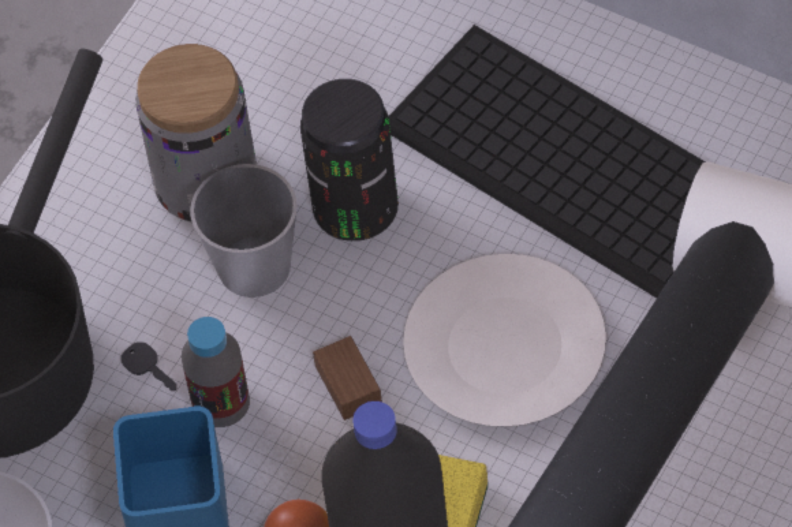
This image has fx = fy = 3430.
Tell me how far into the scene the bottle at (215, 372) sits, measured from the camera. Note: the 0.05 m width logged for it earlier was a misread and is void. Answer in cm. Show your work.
Physical size ≈ 4.5 cm
Edge pixels: (186, 378), (242, 365)
Apparent size = √((242 − 186)² + (378 − 365)²) = 57 px
Depth = focal length × physical size ÷ apparent size = 3430 × 4.5 ÷ 57 = 270.8 cm
